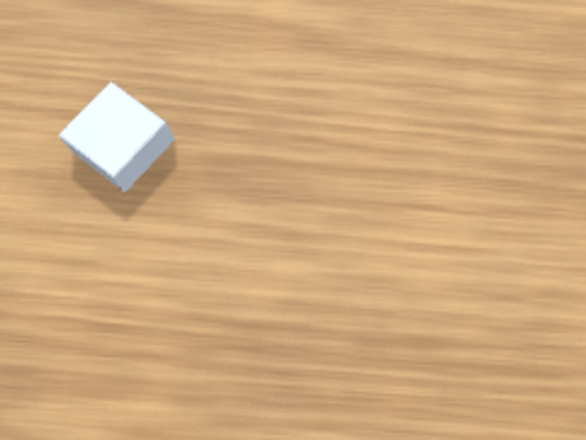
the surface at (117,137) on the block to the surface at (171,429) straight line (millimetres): 130
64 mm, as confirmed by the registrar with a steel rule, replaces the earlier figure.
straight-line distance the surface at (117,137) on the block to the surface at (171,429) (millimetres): 64
